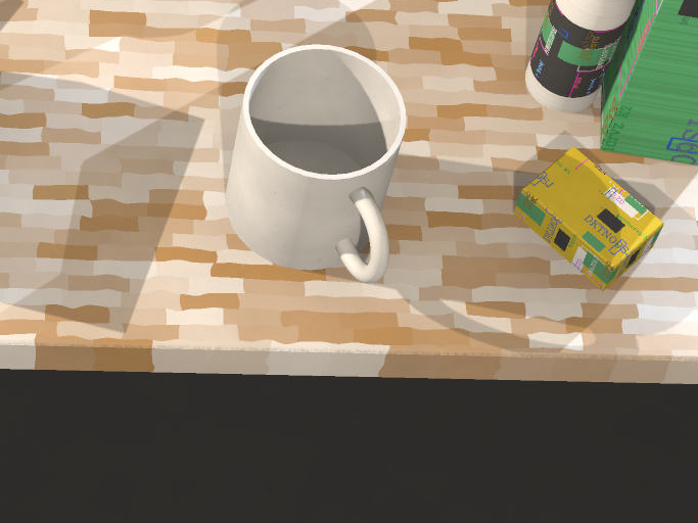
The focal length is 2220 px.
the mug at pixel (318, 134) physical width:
0.08m
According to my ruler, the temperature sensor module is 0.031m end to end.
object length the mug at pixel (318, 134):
0.12m
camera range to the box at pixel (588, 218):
1.23m
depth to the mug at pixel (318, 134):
1.25m
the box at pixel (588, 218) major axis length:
0.07m
